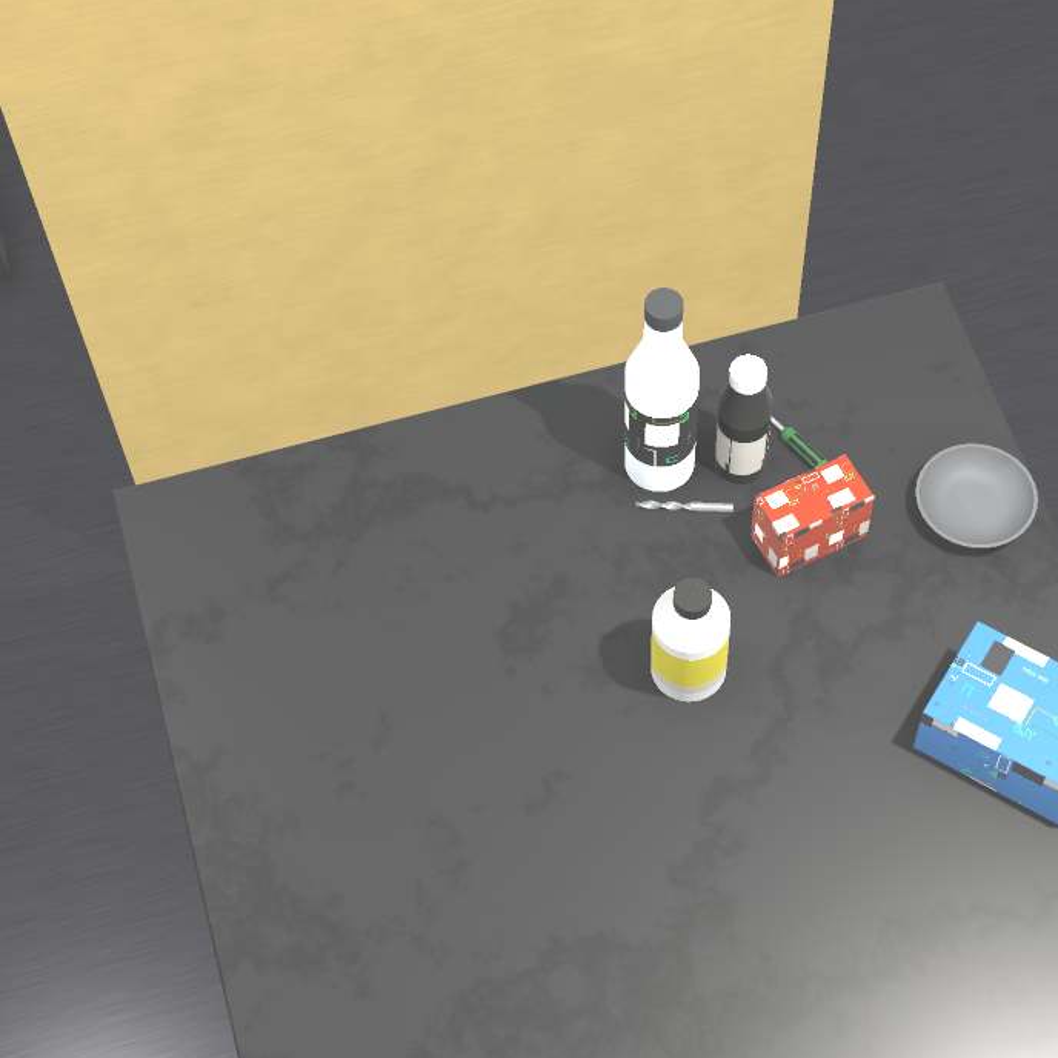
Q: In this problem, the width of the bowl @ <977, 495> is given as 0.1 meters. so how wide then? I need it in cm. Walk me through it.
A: Real size = 10.0 cm (as stated)
Answer: 10.0 cm
